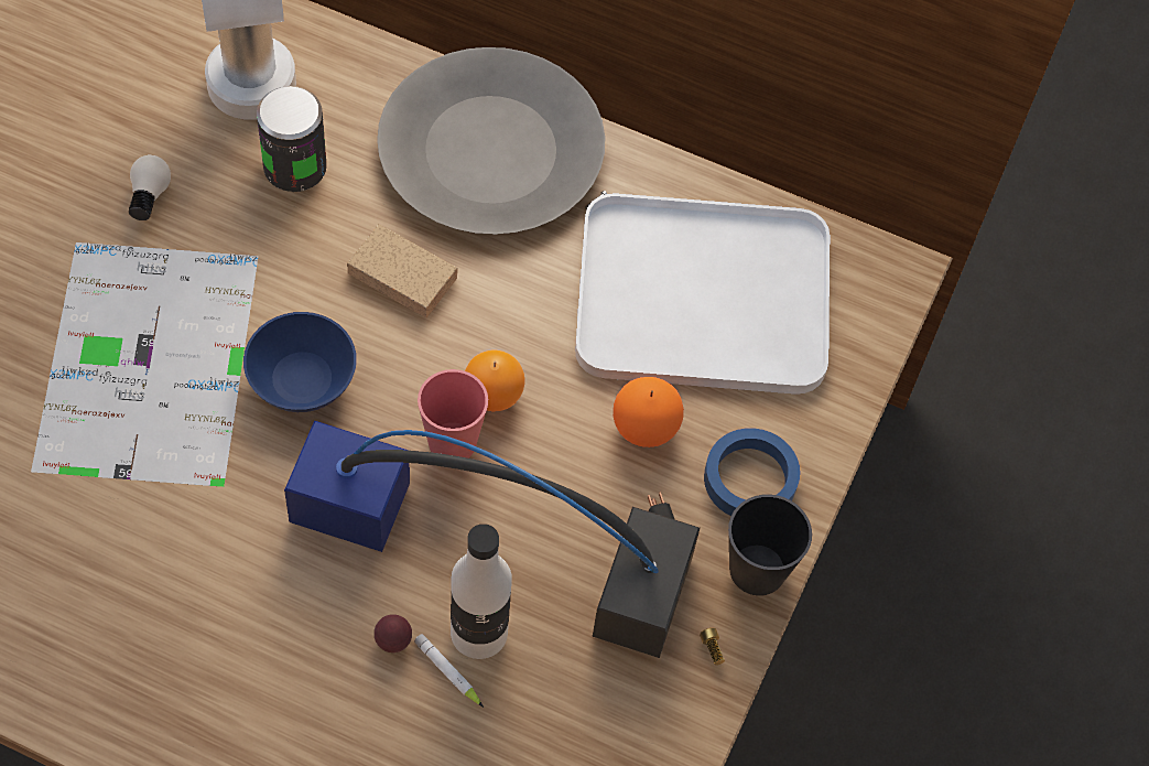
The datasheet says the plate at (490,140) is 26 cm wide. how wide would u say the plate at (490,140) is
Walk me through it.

True span ~ 26.0 cm (as stated)
So the width is 26.0 cm.
